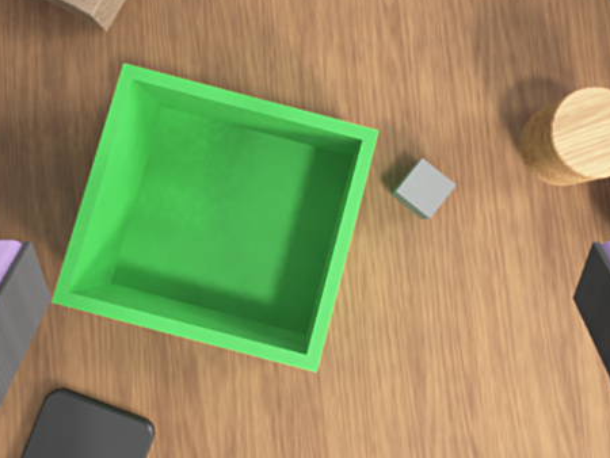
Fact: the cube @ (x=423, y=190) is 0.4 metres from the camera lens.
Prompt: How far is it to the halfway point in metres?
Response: 0.2

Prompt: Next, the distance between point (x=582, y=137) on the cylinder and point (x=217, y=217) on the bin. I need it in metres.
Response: 0.244

